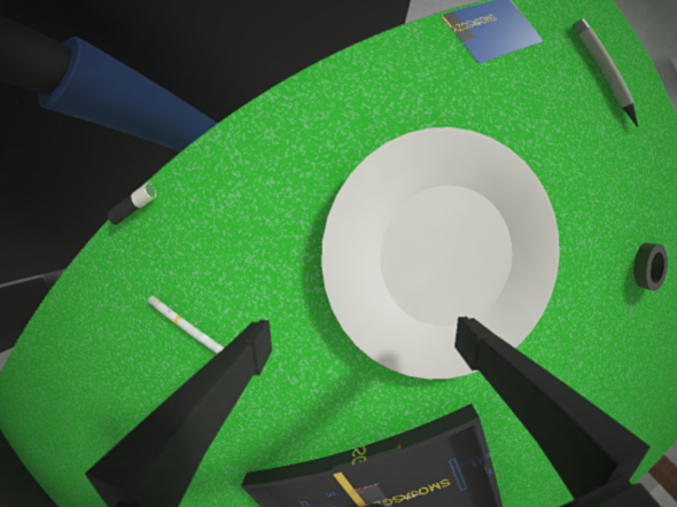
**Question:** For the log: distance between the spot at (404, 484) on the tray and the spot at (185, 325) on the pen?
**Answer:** 25.6 cm

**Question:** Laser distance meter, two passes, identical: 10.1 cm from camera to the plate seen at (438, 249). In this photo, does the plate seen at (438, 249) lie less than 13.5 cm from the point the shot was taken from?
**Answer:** Yes

